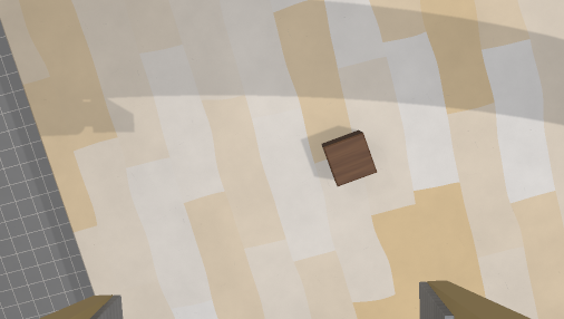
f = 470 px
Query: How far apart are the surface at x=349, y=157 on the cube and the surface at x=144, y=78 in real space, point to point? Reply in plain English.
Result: The distance is about 216 mm.
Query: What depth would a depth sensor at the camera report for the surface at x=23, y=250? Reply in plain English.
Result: Looks like 1305 mm.
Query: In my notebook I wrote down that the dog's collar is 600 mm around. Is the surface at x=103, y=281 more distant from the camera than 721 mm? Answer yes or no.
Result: no
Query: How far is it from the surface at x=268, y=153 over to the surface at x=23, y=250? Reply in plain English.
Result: The distance is about 1106 mm.
